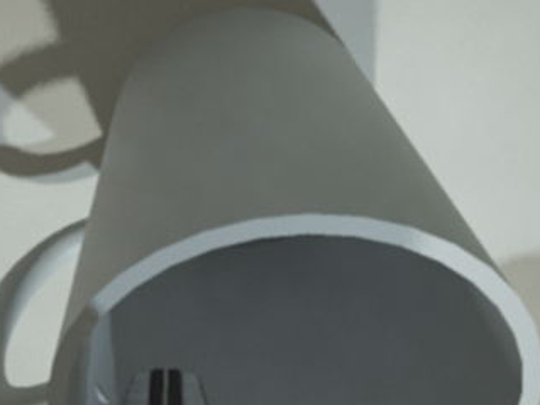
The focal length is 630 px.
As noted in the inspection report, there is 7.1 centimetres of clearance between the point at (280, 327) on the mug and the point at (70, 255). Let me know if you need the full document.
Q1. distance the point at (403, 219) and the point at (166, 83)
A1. ~8.2 centimetres

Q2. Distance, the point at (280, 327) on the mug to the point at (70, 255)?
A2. 7.1 centimetres

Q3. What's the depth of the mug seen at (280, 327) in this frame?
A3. ~20.1 centimetres

